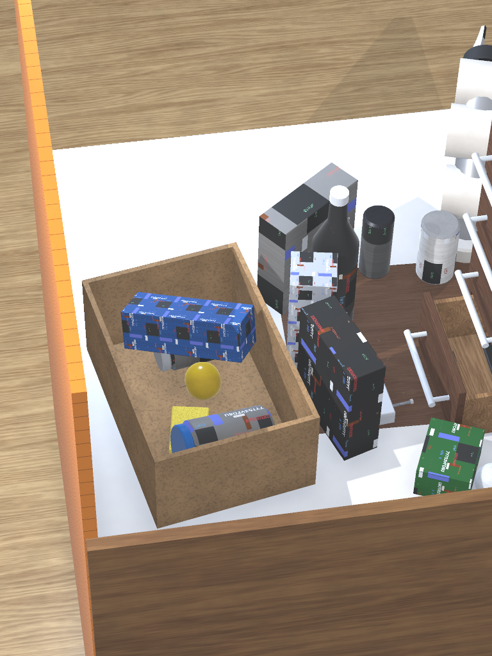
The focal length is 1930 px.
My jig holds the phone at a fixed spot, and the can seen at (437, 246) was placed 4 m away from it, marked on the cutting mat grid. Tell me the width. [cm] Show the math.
Distance from the camera = 400.0 cm, as given
Opposite edges: (418, 245), (457, 249)
Apparent size = sqrt((457 - 418)^2 + (249 - 245)^2) = 39 px
Actual size = distance from the camera * apparent size / focal length = 400.0 * 39 / 1930 = 8.1 cm
